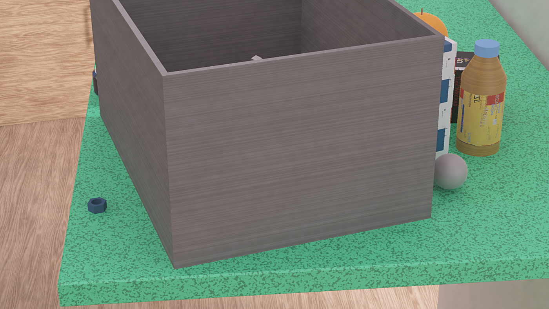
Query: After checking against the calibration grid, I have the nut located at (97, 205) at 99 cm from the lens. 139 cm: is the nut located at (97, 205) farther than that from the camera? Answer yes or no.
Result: no
